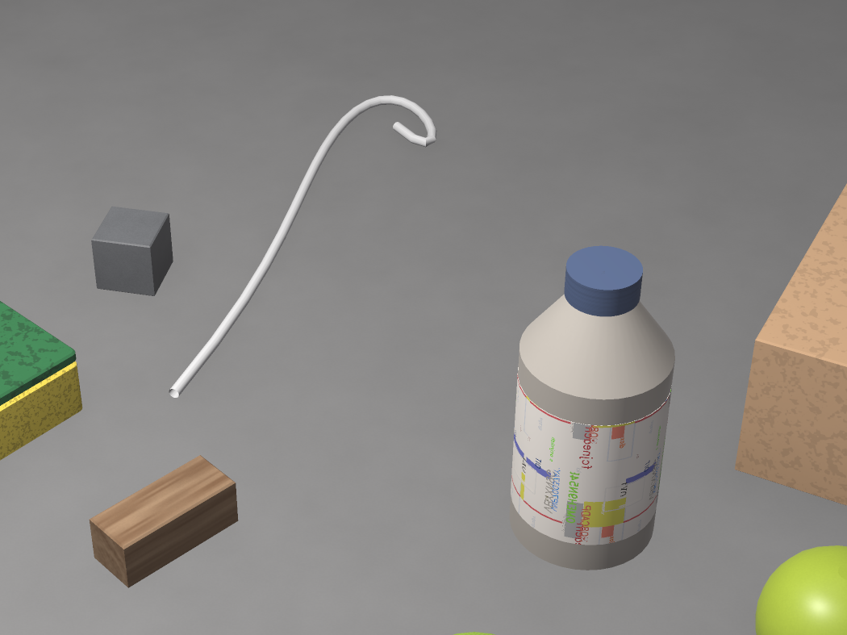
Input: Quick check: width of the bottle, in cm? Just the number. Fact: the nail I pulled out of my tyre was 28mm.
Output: 6.1
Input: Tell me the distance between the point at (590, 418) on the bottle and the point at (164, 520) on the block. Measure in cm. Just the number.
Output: 18.6
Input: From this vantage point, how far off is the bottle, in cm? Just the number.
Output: 71.9
